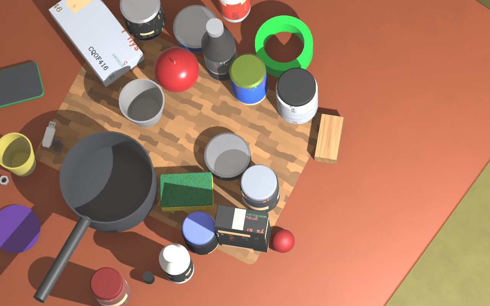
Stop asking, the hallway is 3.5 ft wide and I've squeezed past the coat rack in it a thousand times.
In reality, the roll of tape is 0.4 ft wide.
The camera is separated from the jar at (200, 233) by 9.8 ft.
